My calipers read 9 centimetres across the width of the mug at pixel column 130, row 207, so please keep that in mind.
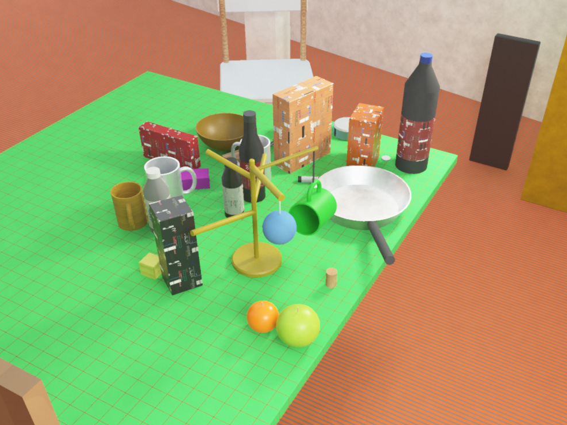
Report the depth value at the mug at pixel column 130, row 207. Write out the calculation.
Actual size ≈ 9.0 cm (given)
Endpoints: (114, 209), (144, 203)
Apparent size = √((144 - 114)² + (209 - 203)²) = 31 px
Focal length ≈ 630 px
Distance from the camera = focal length · actual size / apparent size = 630 · 9.0 / 31 = 182.9 cm
